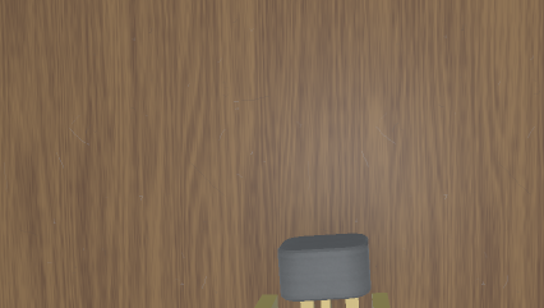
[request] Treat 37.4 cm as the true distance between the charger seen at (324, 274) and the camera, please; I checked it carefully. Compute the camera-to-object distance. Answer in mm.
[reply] 374 millimeters.
